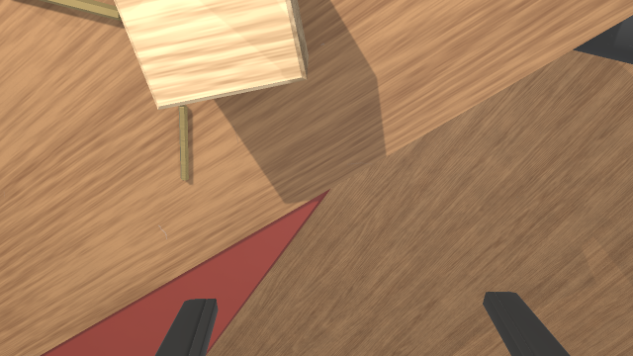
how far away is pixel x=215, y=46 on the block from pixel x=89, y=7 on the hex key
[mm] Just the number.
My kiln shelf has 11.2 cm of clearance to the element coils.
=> 81
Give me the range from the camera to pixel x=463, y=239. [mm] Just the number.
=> 1199
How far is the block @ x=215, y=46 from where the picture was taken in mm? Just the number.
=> 120
